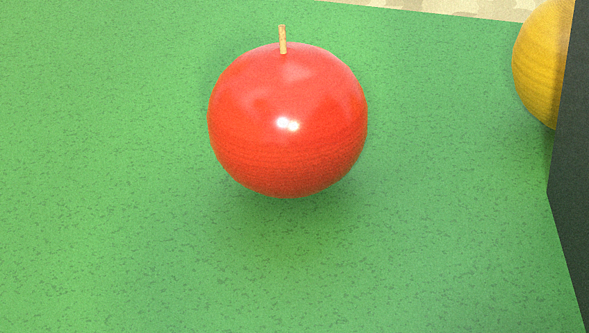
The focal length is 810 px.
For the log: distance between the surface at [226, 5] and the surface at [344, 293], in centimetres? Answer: Around 25.3 cm.
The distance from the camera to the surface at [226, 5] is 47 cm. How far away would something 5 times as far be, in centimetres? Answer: 235 cm.
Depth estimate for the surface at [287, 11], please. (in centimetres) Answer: Around 45.8 cm.
